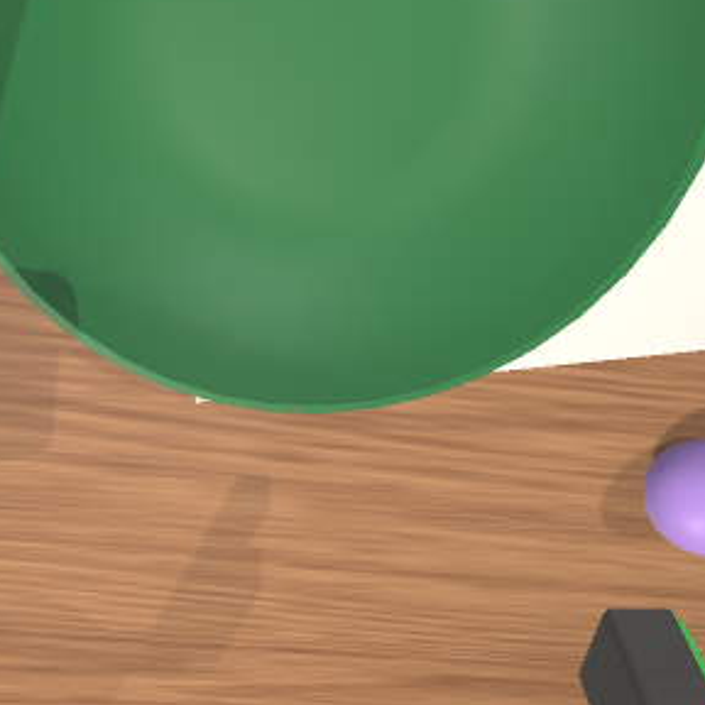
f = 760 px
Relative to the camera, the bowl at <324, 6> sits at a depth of 0.177 m.
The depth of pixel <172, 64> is 0.181 m.
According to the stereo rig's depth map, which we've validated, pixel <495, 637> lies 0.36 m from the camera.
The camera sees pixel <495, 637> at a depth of 0.36 m.
